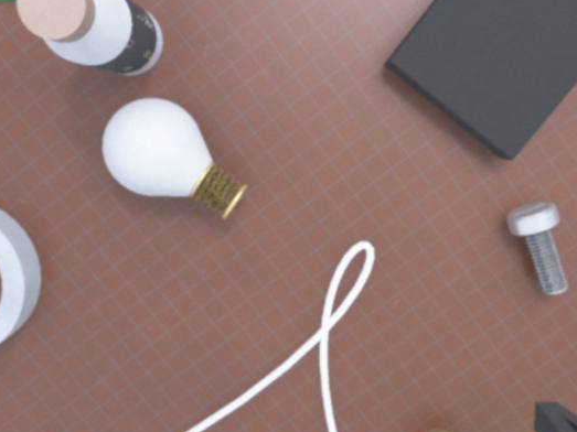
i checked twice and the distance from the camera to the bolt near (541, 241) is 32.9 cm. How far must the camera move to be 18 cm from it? That comes to 14.9 cm.
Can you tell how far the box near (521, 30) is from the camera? In camera coordinates, the box near (521, 30) has a depth of 30.8 cm.
